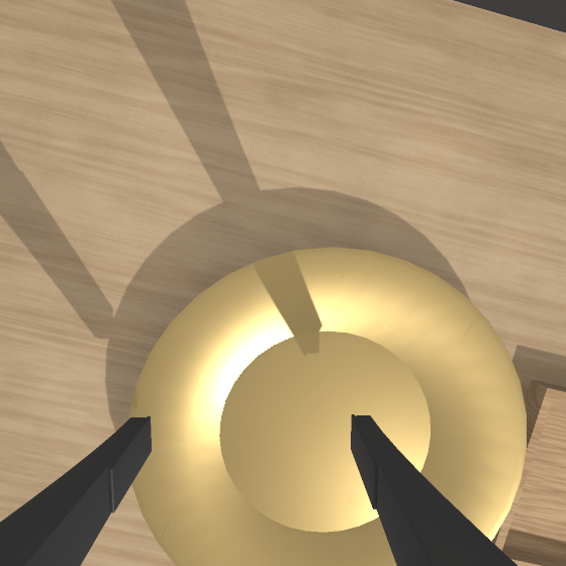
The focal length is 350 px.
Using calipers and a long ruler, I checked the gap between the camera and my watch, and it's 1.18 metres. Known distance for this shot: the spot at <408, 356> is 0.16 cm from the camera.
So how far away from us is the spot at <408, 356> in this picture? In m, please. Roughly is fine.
0.16 cm can't be right. It looks like about 0.16 metres.
